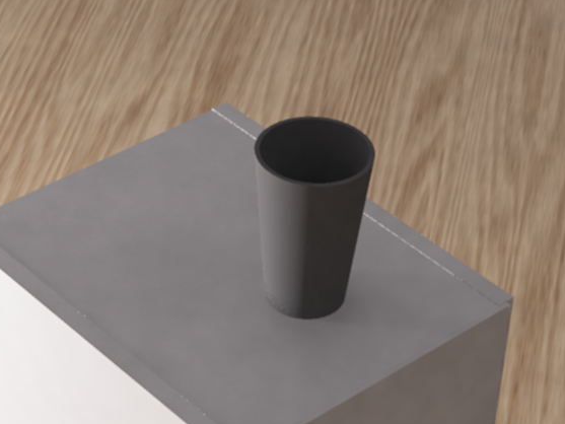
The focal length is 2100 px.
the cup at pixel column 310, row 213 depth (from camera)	1.2 meters
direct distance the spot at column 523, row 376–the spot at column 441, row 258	0.8 meters
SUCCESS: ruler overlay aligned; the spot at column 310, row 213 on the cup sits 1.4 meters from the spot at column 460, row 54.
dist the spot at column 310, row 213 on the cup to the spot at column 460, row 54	1.4 meters
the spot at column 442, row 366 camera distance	1.3 meters
